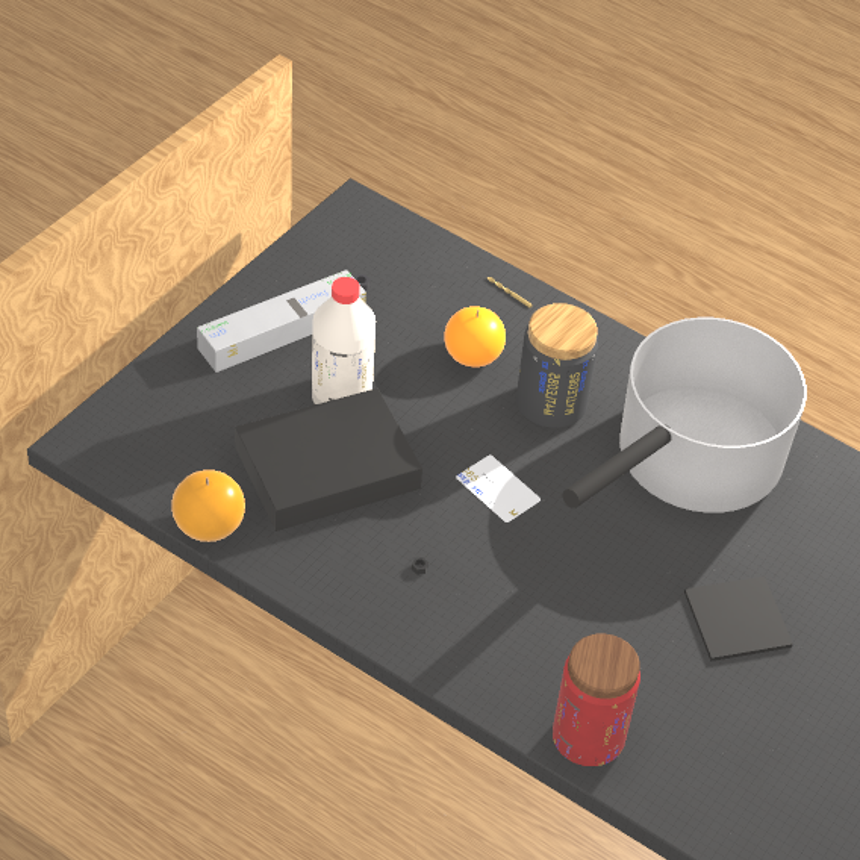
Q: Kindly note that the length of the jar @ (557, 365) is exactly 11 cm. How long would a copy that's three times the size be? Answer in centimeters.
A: 33 cm
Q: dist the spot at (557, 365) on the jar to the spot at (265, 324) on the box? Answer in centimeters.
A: ~27 cm
